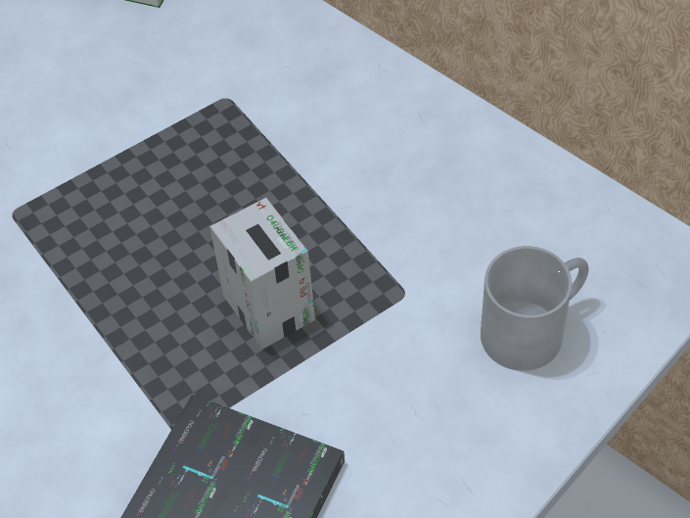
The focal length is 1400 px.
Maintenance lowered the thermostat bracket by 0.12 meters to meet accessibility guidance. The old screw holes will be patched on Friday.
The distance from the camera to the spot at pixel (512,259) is 1.4 meters.
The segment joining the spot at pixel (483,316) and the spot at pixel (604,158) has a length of 0.5 meters.
